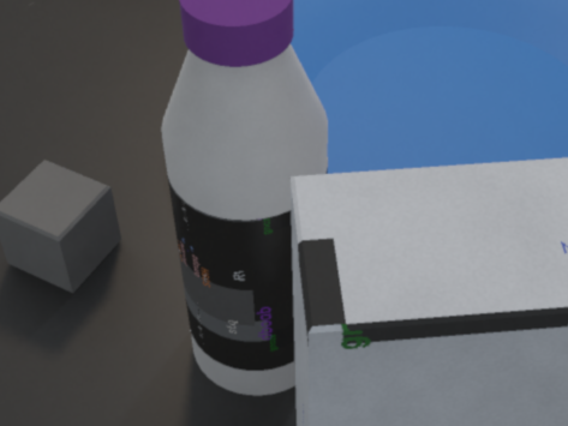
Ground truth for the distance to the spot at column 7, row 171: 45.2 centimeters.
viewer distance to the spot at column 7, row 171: 45.2 centimeters
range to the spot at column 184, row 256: 33.4 centimeters
